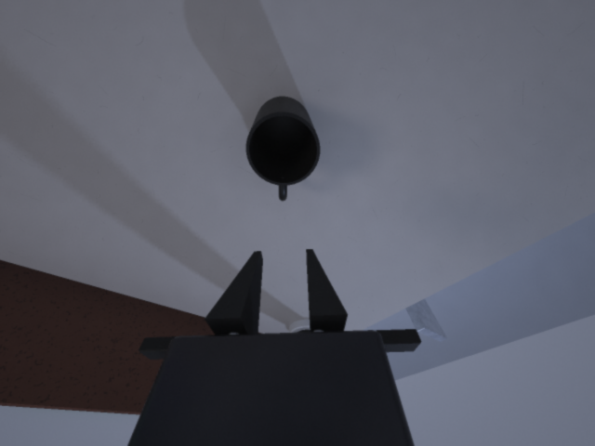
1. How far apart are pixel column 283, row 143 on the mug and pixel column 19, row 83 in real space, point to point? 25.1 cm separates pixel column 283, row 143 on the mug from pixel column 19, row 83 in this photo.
25.1 cm
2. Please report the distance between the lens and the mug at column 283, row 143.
24.1 cm
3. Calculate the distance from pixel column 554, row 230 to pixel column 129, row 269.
73.7 cm
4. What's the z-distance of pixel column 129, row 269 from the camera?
36.6 cm
